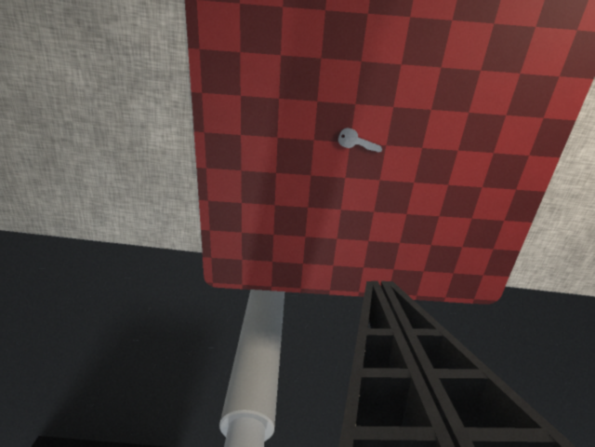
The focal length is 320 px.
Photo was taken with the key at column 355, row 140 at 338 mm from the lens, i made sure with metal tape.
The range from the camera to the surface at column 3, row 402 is 1907 mm.
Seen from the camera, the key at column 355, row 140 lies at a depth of 338 mm.
